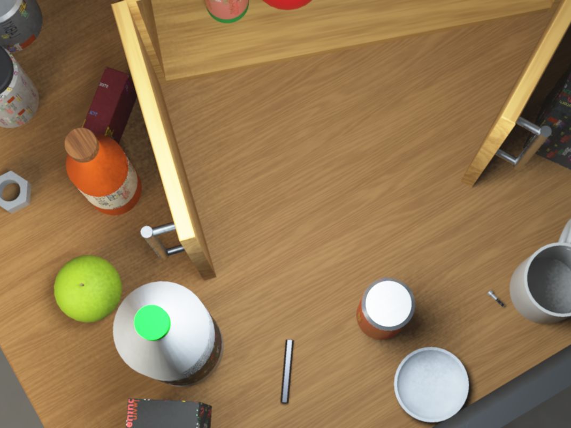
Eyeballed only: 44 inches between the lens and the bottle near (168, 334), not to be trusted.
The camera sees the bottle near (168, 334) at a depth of 45.2 inches.
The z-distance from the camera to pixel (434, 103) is 58.2 inches.
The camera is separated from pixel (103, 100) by 55 inches.
